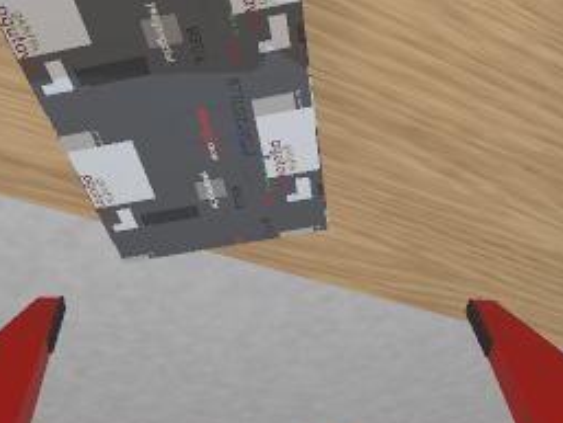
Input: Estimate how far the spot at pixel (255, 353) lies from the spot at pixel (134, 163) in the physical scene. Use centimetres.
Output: 213.6
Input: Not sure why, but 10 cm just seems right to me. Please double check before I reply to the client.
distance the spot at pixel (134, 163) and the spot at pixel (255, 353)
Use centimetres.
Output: 213.6
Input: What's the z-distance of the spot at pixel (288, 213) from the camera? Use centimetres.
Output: 27.8
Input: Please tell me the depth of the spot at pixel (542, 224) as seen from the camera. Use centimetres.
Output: 41.4
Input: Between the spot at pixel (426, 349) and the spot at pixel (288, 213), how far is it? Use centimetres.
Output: 225.2
